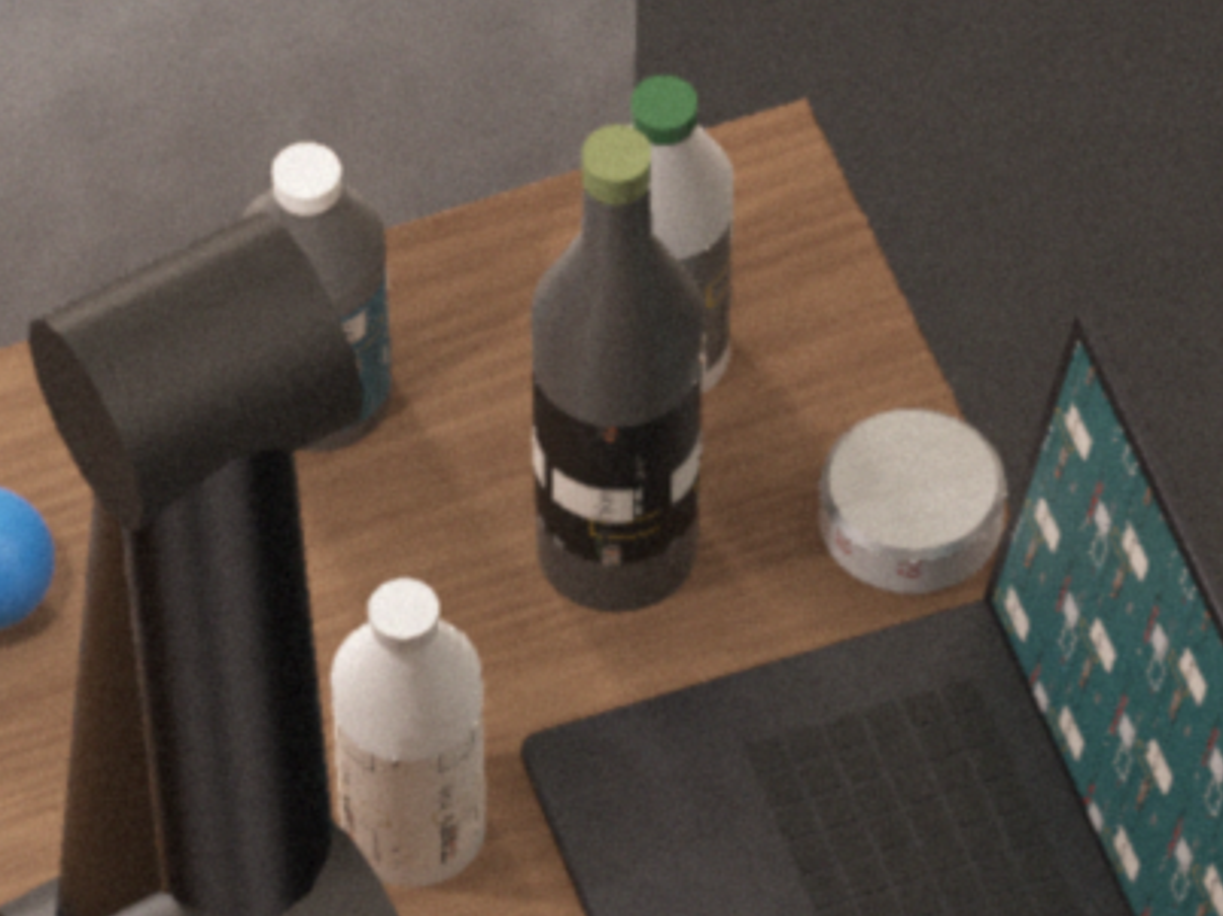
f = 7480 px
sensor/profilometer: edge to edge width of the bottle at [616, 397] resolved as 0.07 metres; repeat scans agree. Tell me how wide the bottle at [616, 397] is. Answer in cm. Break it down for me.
Real span = 7.0 cm, as given
There's nothing to calculate: the width is 7.0 cm.
